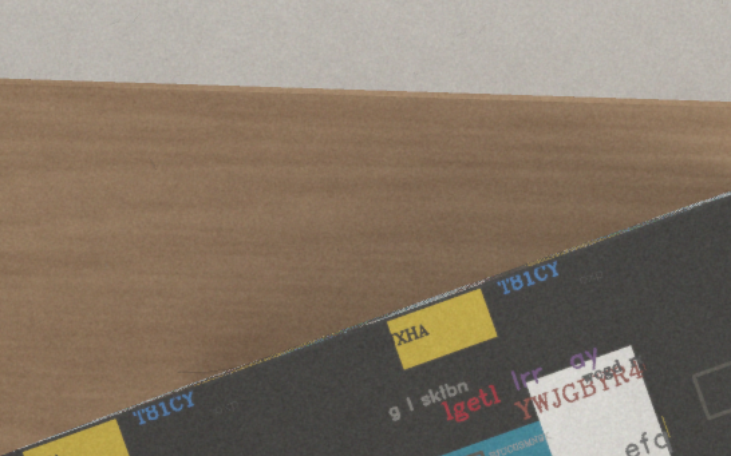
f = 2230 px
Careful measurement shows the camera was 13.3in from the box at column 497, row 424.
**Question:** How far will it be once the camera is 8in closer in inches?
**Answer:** 5.3in

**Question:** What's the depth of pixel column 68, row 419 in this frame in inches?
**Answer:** 21.6in

